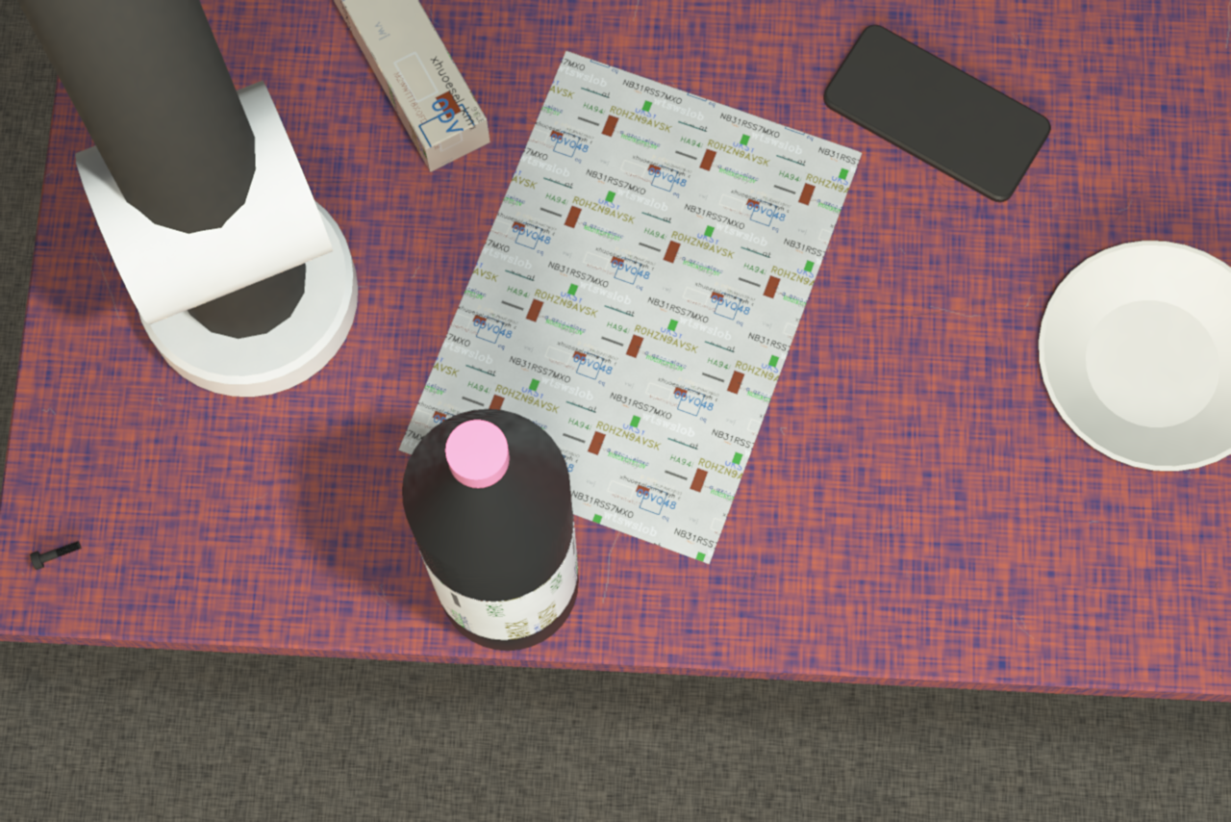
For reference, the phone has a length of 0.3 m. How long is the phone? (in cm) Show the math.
Actual size = 30.0 cm (given)
Answer: 30.0 cm
